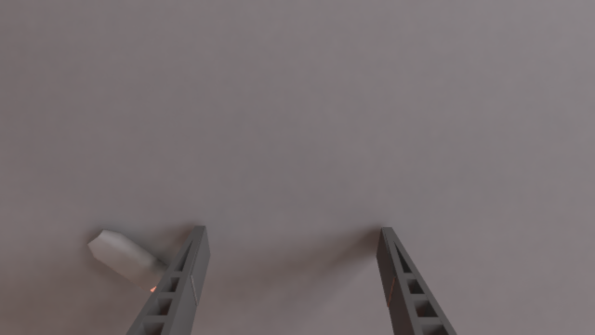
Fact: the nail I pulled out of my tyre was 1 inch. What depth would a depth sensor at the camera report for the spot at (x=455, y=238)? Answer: 6.2 inches
